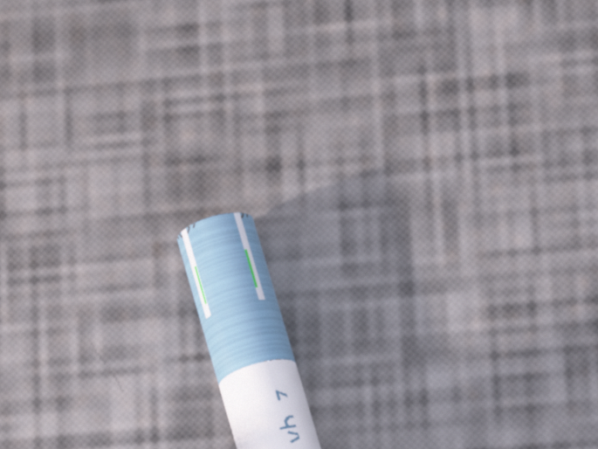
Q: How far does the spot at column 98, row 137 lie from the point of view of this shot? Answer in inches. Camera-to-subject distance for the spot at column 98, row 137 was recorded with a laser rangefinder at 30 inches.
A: 30 inches.
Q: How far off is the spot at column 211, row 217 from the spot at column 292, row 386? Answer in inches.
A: About 1.5 inches.
